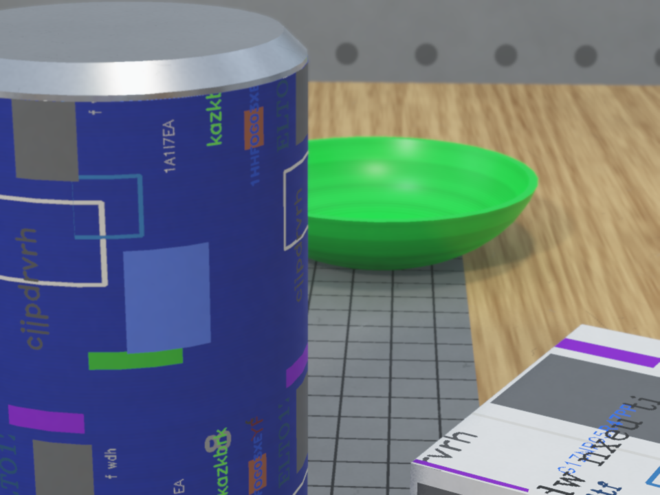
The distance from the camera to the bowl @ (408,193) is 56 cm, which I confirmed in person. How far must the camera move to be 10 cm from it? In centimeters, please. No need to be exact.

46 cm

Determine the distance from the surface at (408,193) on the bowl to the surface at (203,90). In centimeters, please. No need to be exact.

34 cm

